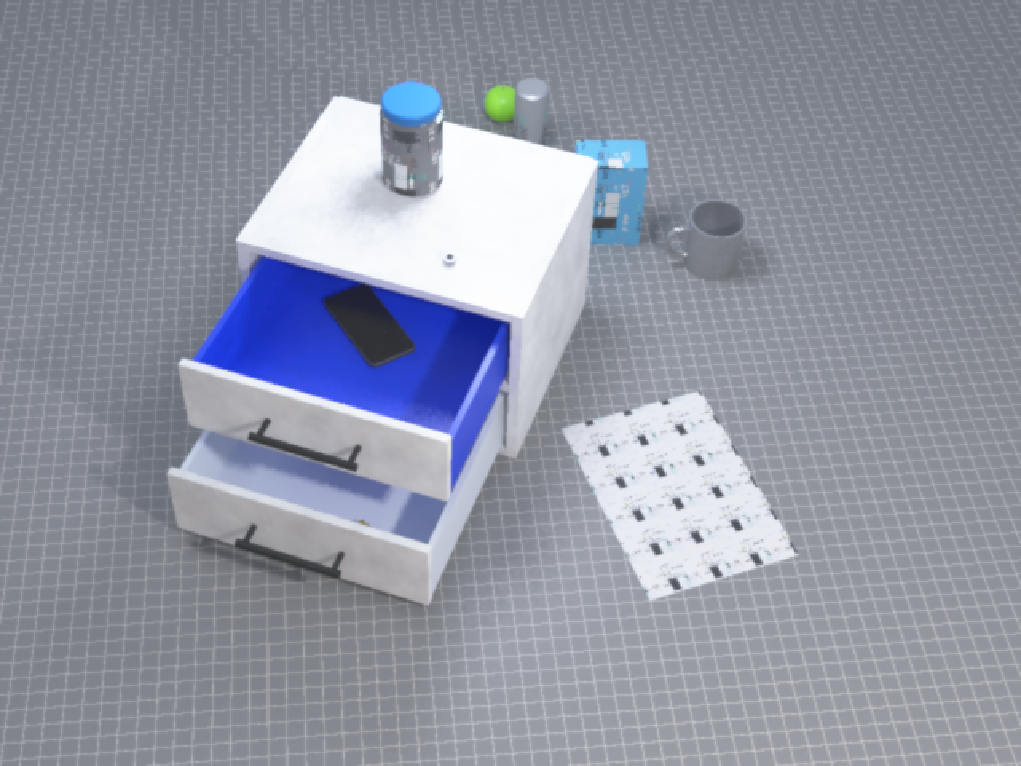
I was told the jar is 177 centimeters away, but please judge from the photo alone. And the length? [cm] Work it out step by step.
Distance from the camera ≈ 199.1 cm
Opposite edges: (411, 83), (411, 195)
Apparent span = 195 − 83 = 112 px
Focal length ≈ 1560 px
Actual span = distance from the camera × apparent span / focal length = 199.1 × 112 / 1560 = 14.3 cm
